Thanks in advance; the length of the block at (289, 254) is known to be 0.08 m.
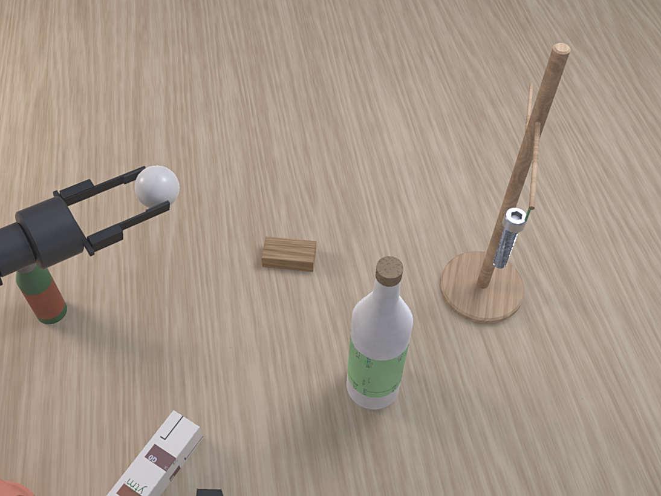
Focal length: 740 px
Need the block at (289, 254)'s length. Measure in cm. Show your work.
True size ≈ 8.0 cm (your figure)
No estimate is needed, so the answer is 8.0 cm.
